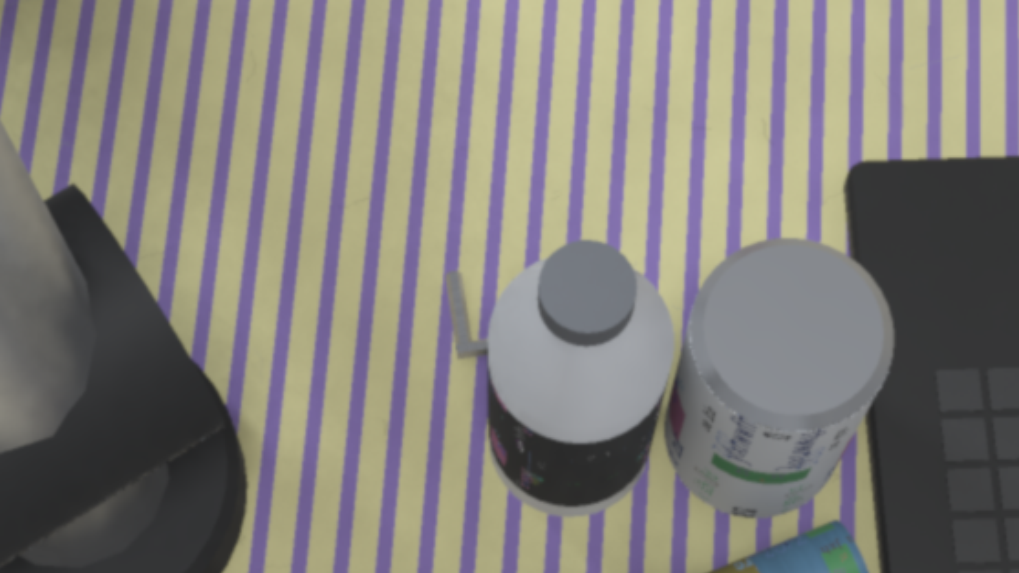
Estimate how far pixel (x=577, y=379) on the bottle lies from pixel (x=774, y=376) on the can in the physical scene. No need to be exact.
0.06 m
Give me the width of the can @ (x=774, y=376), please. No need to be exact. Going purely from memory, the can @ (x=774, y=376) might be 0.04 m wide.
0.06 m
